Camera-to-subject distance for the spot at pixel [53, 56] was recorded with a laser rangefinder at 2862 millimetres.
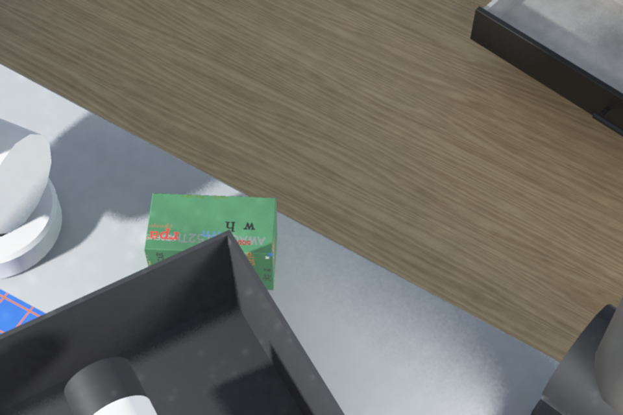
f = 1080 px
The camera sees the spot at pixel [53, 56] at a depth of 2862 millimetres.
